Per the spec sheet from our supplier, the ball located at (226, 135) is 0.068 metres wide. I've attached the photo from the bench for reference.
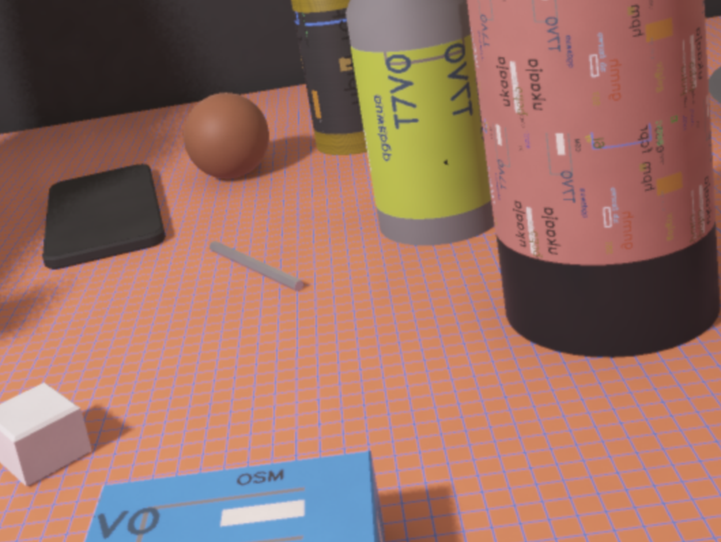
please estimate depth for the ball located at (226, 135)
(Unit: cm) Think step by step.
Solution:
Real size ≈ 6.8 cm (your figure)
Edges: (184, 135), (268, 135)
Size in pixels = 268 - 184 = 84 px
Focal length ≈ 1030 px
Distance = focal length · real size / size in pixels = 1030 · 6.8 / 84 = 83.4 cm
